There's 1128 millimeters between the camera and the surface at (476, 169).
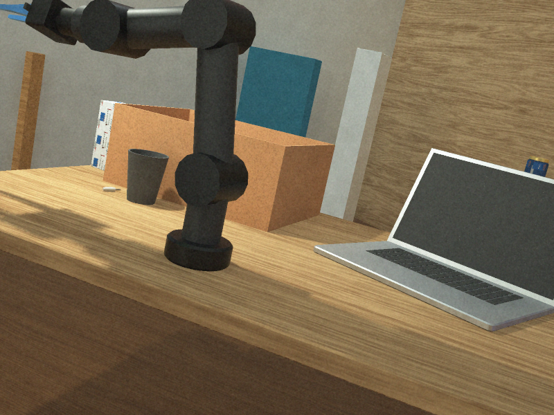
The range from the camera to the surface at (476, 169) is 1128 millimeters.
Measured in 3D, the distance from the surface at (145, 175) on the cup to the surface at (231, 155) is 315 millimeters.
